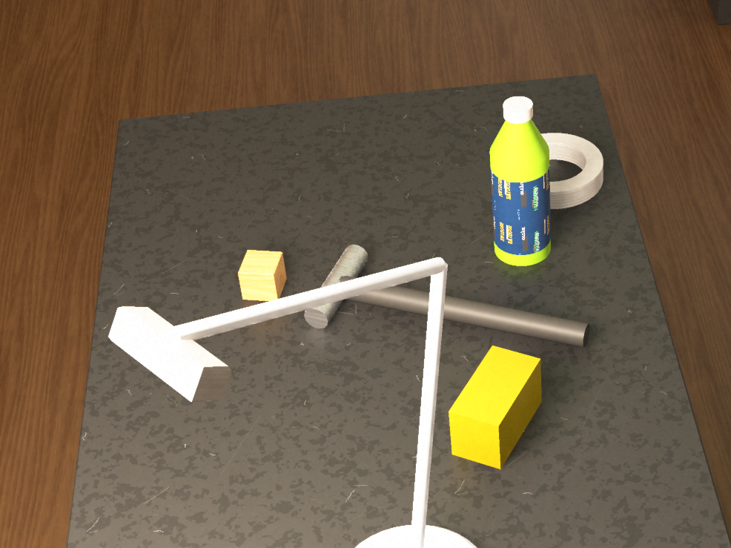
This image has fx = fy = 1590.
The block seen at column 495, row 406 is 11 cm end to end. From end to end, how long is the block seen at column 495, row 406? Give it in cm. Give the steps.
Actual span = 11.0 cm, as given
So the length is 11.0 cm.
